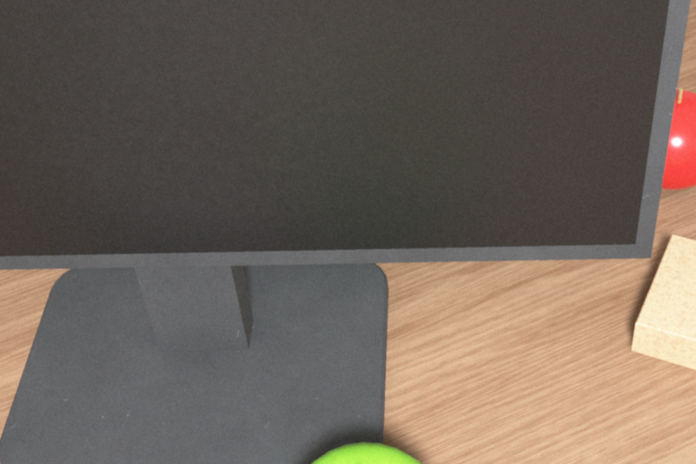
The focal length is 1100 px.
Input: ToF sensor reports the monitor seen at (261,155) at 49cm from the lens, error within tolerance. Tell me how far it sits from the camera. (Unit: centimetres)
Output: 49
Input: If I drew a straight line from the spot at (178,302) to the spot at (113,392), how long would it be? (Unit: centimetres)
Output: 6.1
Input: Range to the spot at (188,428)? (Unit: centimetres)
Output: 56.2
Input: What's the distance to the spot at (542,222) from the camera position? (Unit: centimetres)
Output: 50.9
